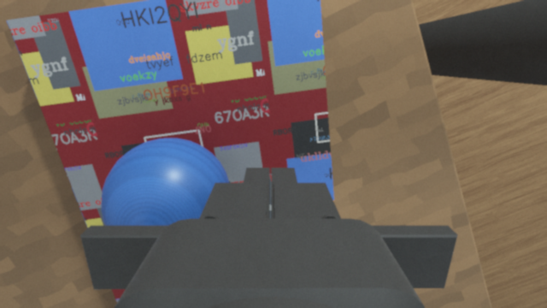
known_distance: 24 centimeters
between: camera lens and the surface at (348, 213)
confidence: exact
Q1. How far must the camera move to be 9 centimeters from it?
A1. 15 centimeters

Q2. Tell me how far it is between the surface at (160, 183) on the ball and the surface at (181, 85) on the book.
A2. 7.2 centimeters

